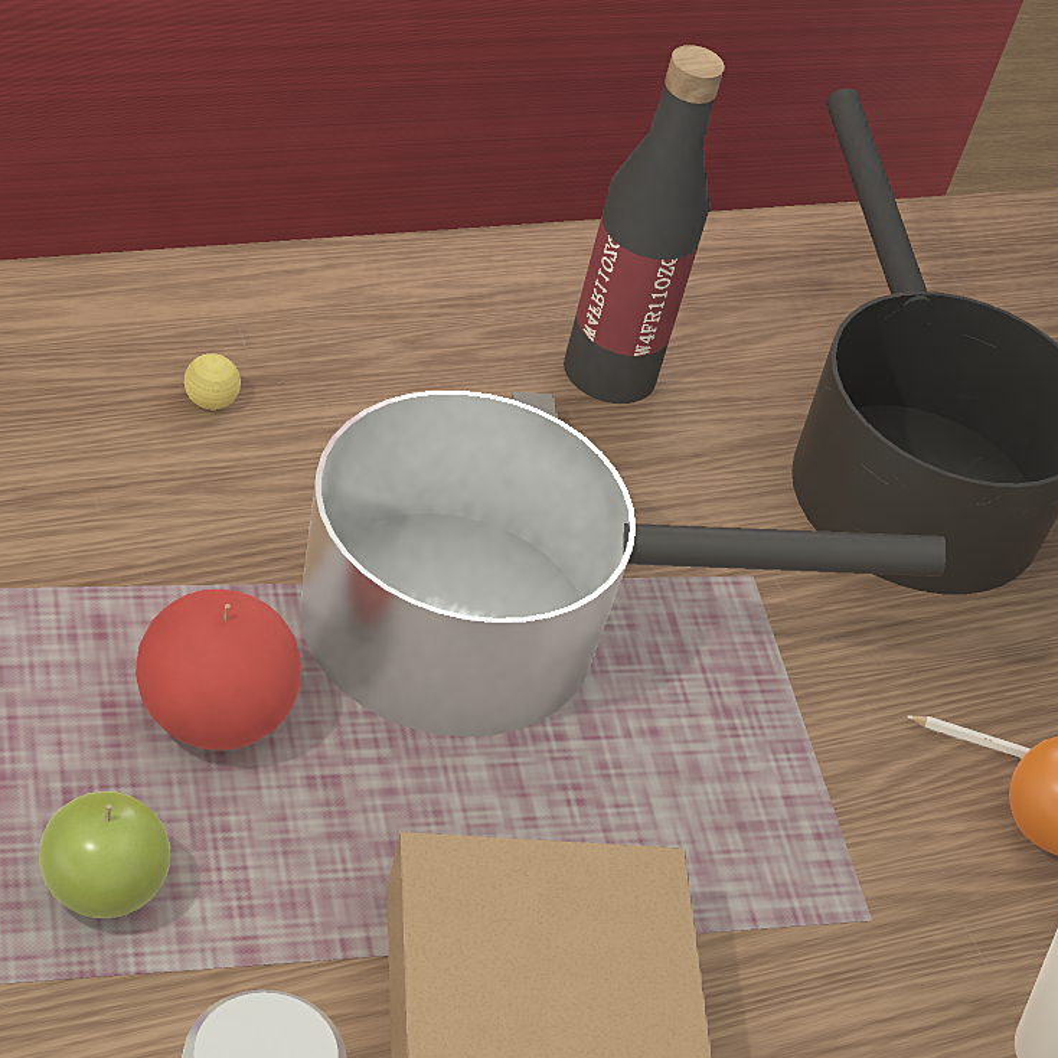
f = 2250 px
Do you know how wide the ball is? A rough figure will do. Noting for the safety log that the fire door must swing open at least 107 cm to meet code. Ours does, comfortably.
I'd estimate 3 cm.
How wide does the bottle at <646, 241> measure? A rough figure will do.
Close to 6 cm.
